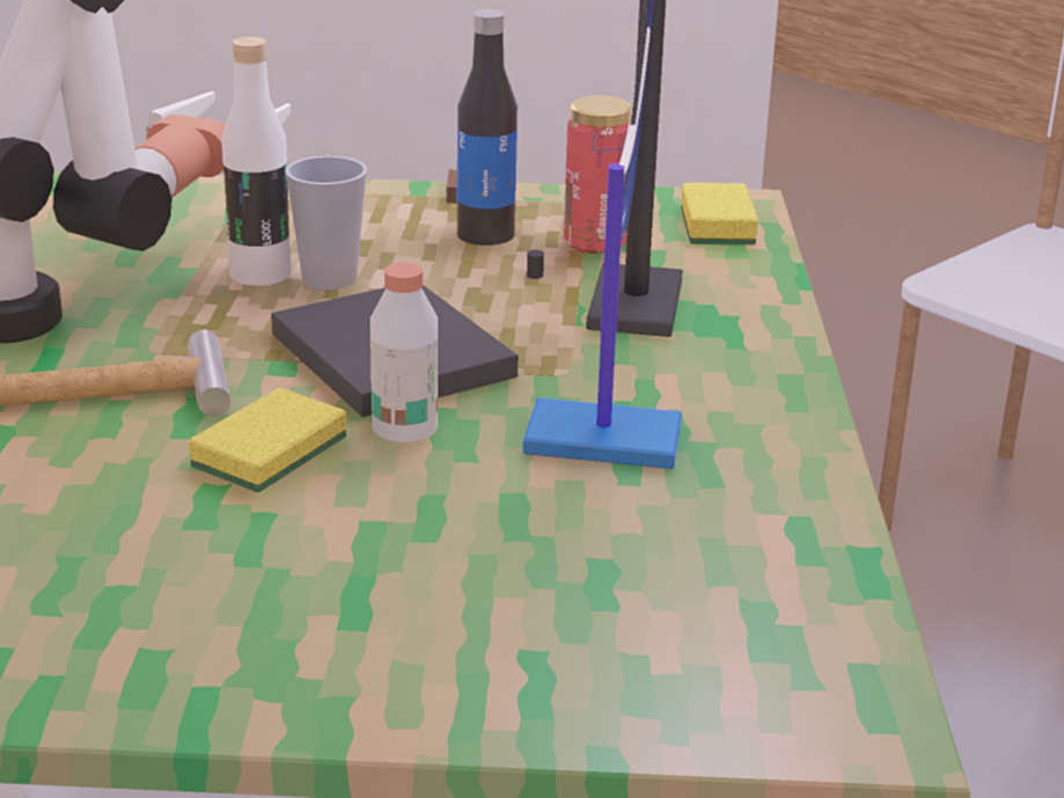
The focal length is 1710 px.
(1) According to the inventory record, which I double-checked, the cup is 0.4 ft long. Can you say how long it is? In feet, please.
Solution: 0.4 ft.
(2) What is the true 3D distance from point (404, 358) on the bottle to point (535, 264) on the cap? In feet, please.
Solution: Roughly 1.1 ft.
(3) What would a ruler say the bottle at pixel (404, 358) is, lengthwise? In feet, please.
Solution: Roughly 0.5 ft.
